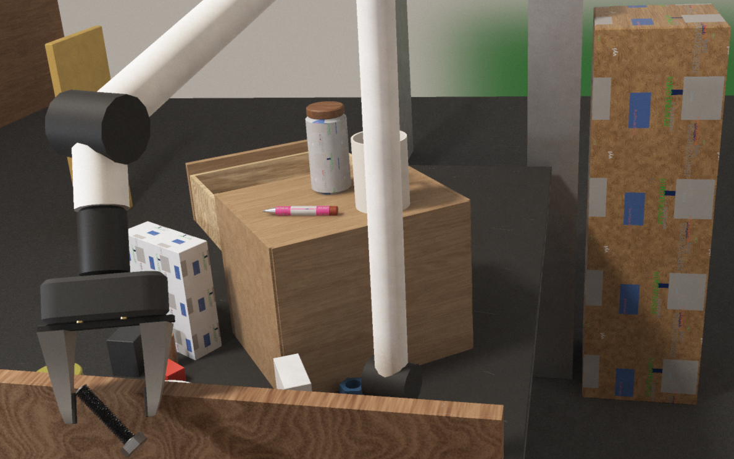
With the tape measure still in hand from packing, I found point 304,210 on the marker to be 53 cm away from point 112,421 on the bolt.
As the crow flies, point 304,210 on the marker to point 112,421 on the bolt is 53 cm.
